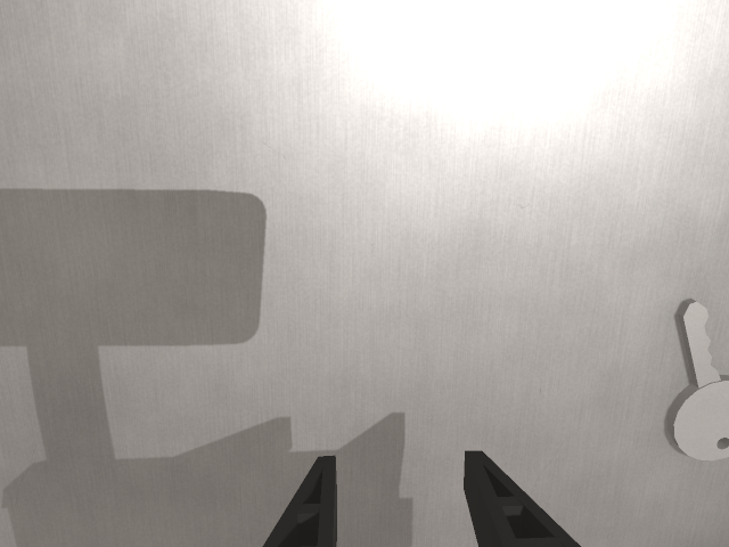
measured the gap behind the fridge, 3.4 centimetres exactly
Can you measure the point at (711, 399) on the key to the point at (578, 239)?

It comes to 6.4 centimetres.

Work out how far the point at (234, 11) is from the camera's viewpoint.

Around 13.5 centimetres.

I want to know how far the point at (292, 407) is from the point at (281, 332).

About 2.3 centimetres, straight-line.

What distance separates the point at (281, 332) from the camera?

Its depth is about 15.9 centimetres.

